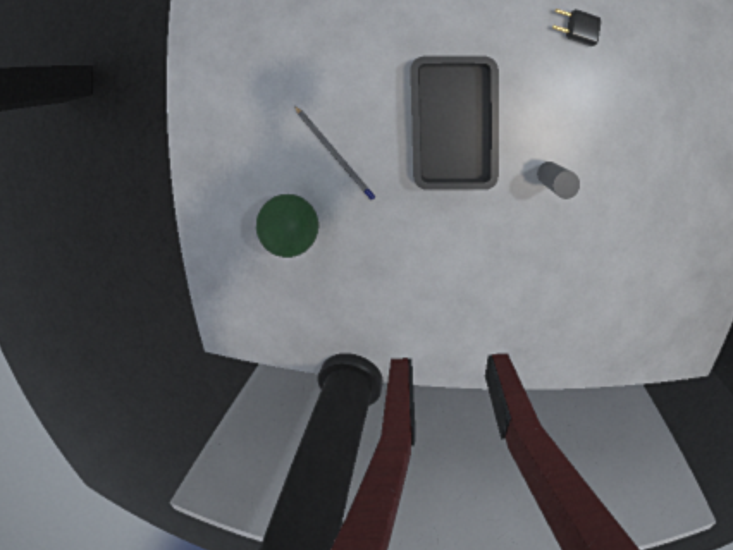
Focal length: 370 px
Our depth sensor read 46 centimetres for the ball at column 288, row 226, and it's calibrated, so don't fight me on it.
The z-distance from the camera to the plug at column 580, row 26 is 32.9 centimetres.
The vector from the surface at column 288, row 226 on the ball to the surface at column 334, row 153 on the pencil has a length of 11.9 centimetres.
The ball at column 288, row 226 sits 46 centimetres from the camera.
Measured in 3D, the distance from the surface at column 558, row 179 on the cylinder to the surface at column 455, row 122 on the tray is 15.4 centimetres.
